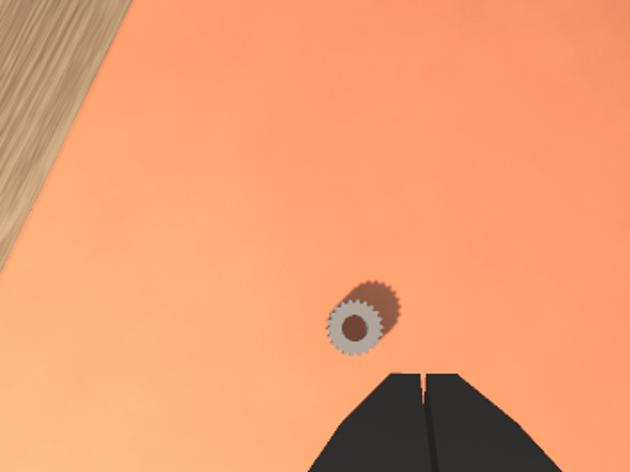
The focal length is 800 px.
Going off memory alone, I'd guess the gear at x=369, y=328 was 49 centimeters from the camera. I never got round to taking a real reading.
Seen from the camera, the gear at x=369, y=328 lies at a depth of 34.9 centimeters.
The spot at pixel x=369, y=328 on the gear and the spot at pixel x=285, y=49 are 13.4 centimeters apart.
